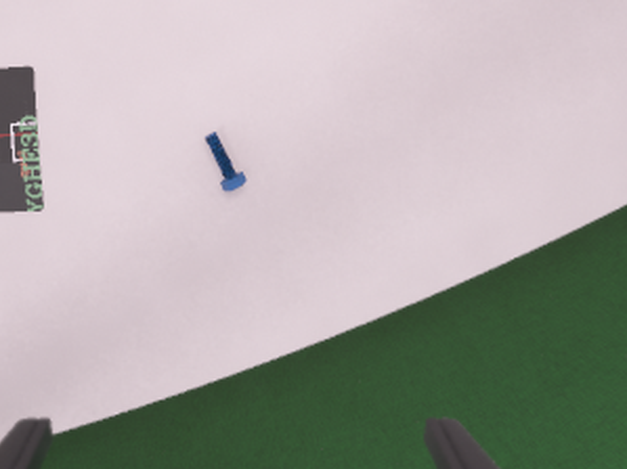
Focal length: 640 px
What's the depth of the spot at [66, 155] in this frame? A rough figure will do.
~35 centimetres

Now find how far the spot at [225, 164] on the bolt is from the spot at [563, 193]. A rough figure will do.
~22 centimetres

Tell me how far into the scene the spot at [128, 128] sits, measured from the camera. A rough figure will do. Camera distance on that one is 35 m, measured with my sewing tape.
Roughly 35 centimetres. The 35 m figure must have the wrong number or unit.

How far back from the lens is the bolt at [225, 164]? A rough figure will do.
~35 centimetres

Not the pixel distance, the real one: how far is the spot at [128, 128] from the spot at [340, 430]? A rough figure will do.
~40 centimetres

